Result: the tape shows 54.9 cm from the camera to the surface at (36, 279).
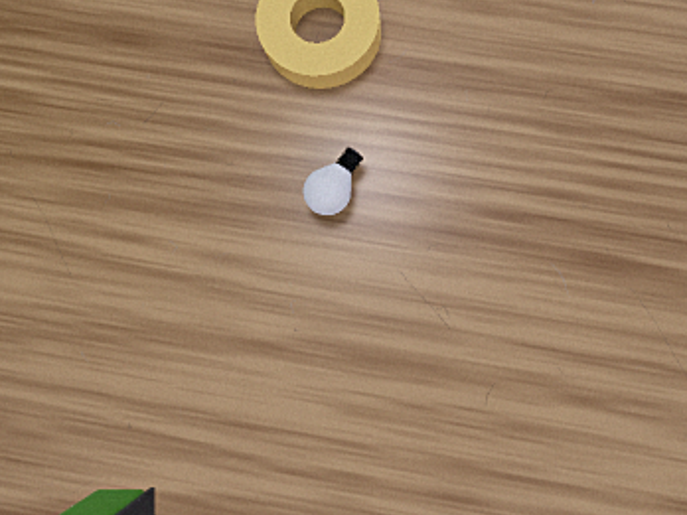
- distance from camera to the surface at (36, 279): 54.9 cm.
